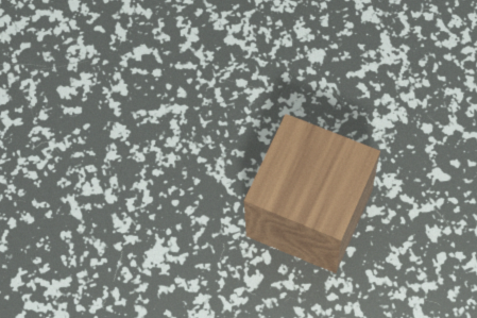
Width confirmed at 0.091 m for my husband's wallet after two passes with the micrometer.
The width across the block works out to 0.051 m.
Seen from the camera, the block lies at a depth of 0.515 m.
